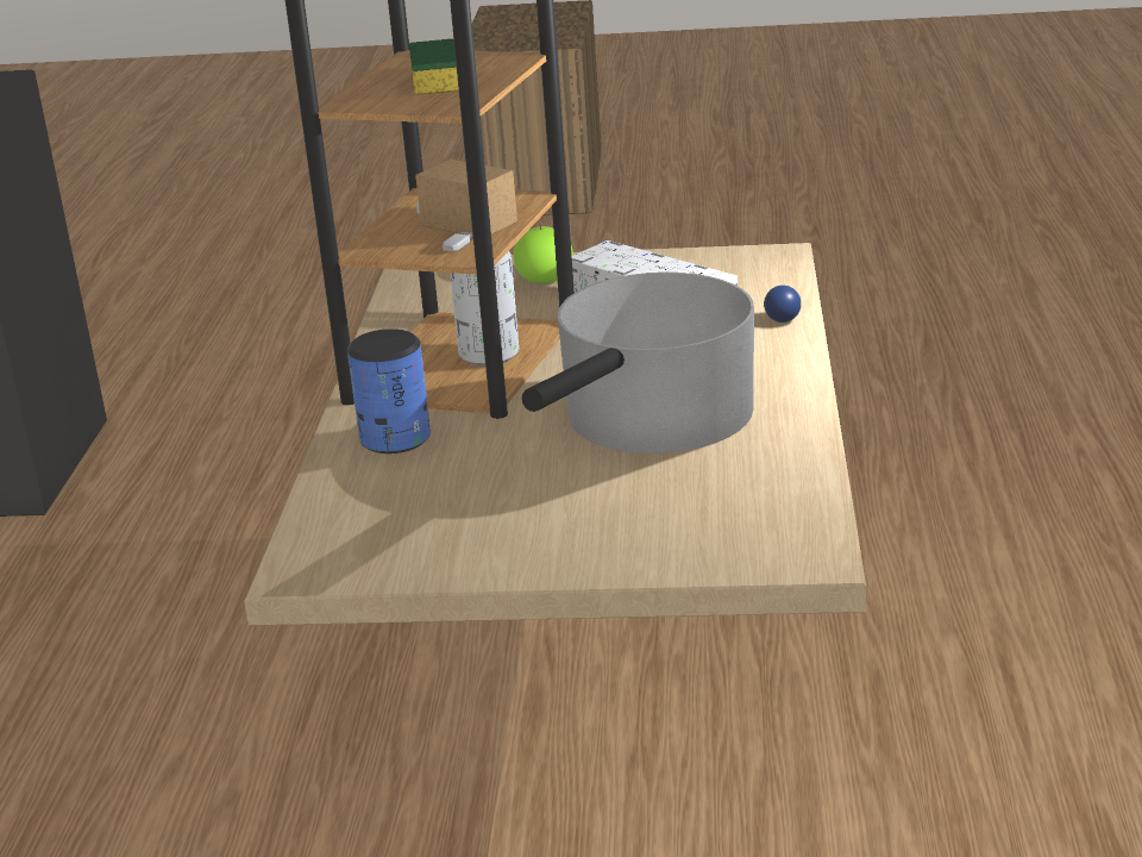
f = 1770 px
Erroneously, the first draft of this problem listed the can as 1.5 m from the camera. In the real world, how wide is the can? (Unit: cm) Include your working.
Distance from the camera ≈ 178.0 cm
Opposite edges: (353, 395), (424, 387)
Apparent size = √((424 - 353)² + (395 - 387)²) = 71 px
True size = distance from the camera · apparent size / focal length = 178.0 · 71 / 1770 = 7.1 cm
